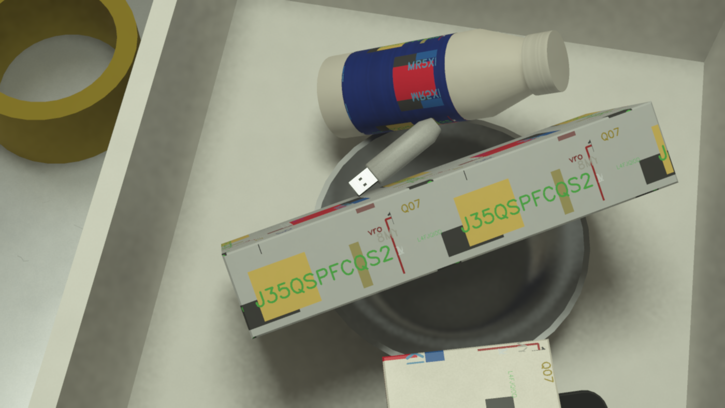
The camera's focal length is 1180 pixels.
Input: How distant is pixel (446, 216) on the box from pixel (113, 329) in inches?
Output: 6.5 inches.
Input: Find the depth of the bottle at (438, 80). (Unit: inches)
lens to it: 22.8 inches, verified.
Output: 22.8 inches.
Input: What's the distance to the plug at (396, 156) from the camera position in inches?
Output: 22.4 inches.
